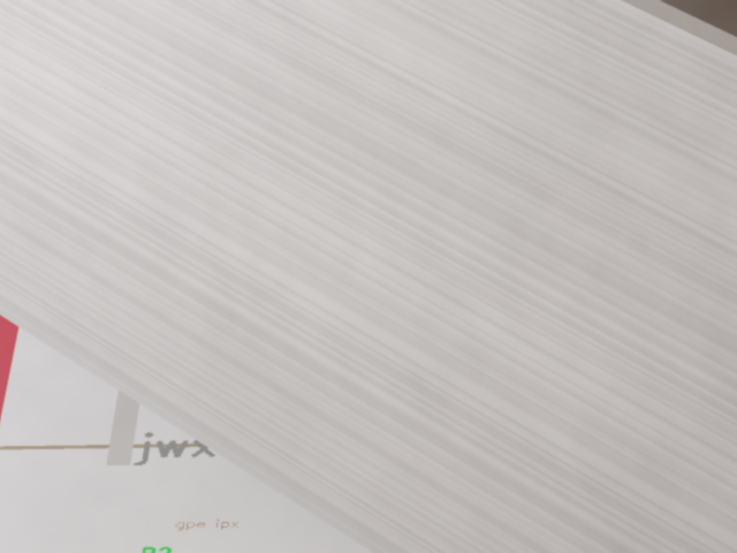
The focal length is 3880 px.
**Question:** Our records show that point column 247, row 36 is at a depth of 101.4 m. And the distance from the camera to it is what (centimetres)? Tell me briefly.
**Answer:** That 101.4 m doesn't fit this picture. I'd estimate 101.4 centimetres.

